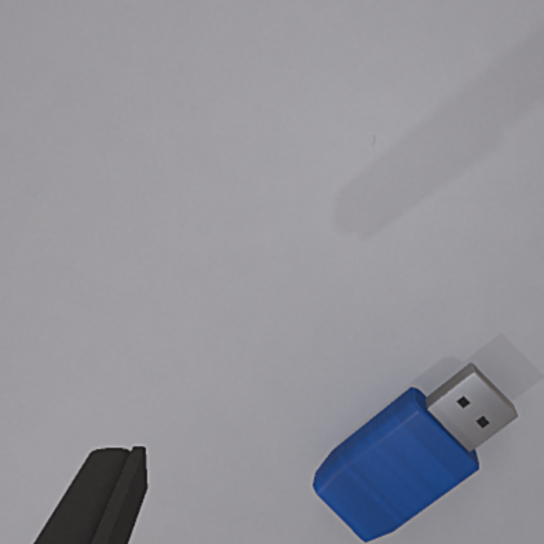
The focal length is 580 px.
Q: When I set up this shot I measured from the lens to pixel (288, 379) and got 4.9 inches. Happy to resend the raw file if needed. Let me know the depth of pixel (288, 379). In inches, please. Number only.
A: 4.9
